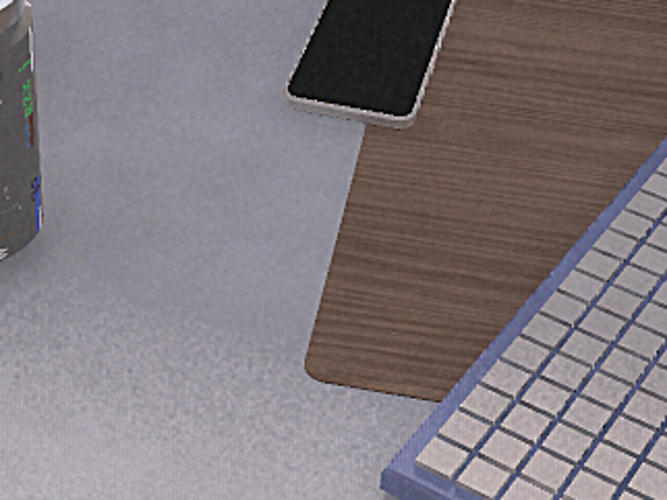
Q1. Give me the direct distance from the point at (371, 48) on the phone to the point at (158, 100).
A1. 0.127 m

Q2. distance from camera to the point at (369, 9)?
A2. 0.932 m

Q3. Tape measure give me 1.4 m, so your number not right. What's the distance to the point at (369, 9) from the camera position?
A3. 1.4 m

